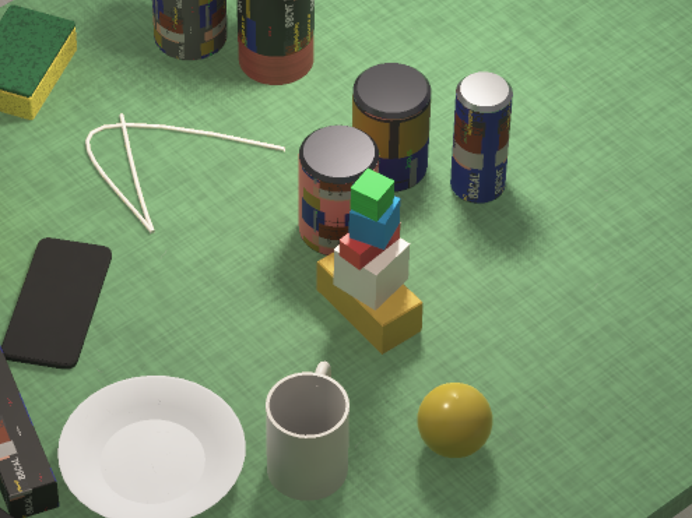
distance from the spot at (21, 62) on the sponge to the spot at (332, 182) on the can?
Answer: 0.38 metres
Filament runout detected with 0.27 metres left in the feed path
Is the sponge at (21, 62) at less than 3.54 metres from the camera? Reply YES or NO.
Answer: YES
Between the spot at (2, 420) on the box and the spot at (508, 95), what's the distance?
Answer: 0.56 metres
